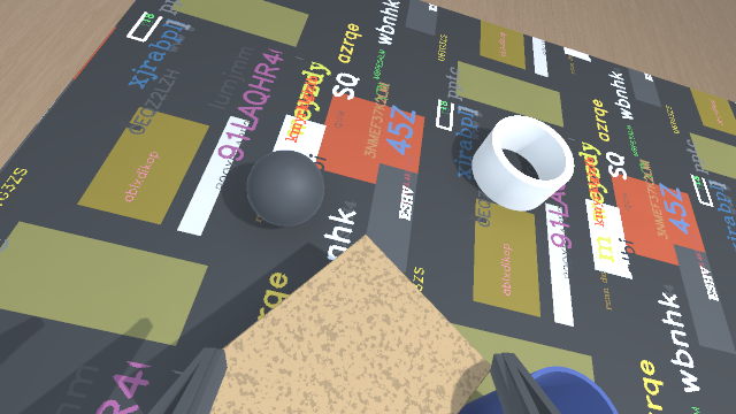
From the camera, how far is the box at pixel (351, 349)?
26.7 cm
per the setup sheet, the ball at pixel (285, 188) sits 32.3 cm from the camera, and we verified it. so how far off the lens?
32.3 cm
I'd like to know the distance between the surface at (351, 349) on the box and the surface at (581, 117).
46.3 cm
